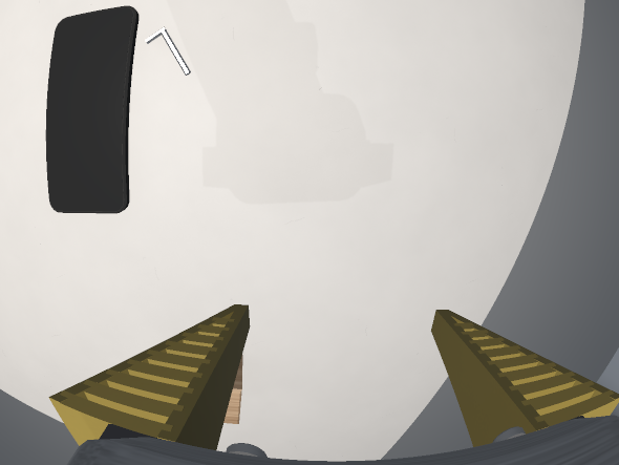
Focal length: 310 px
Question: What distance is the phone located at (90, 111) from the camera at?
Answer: 15.7 centimetres

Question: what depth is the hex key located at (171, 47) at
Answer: 15.9 centimetres

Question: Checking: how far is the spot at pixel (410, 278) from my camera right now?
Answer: 24.2 centimetres

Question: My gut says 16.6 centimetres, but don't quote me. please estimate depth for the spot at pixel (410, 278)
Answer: 24.2 centimetres

